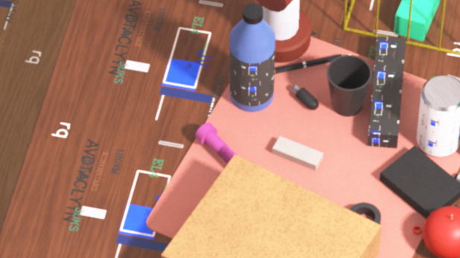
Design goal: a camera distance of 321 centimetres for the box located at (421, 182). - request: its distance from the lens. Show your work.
Real size ~ 10.7 cm
Opposite edges: (395, 161), (449, 205)
Apparent size = sqrt((449 - 395)**2 + (205 - 161)**2) = 70 px
Focal length ~ 2540 px
Depth = focal length * real size / apparent size = 2540 * 10.7 / 70 = 388.3 cm
